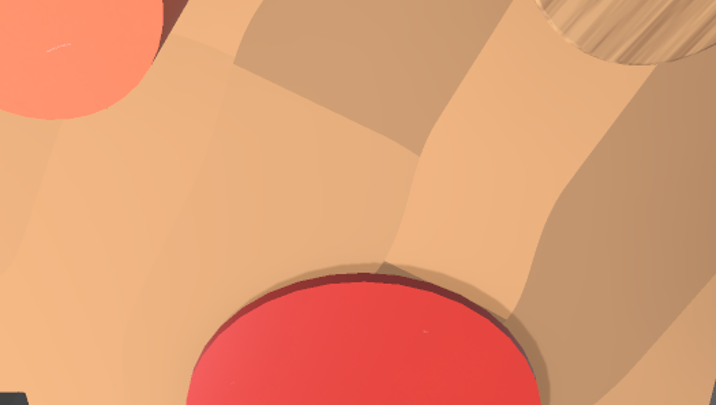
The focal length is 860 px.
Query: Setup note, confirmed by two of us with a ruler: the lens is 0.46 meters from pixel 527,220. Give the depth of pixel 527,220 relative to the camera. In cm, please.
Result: 46 cm
